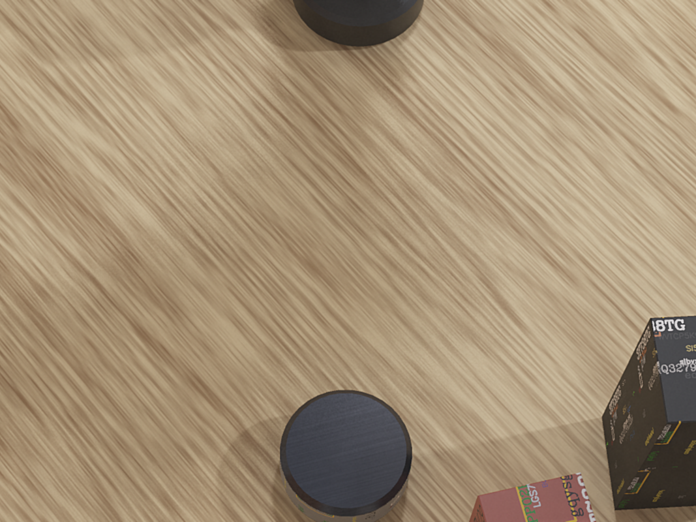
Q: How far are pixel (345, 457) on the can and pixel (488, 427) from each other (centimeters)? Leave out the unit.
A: 10.8
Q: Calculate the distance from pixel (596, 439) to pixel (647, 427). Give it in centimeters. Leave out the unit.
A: 12.8
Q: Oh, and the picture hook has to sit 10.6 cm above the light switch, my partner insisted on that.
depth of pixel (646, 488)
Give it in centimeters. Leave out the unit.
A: 105.2
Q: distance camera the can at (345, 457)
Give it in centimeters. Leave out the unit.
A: 106.6
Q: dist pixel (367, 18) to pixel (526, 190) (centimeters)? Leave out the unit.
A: 16.9
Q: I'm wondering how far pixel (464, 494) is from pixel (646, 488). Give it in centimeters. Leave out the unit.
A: 11.9
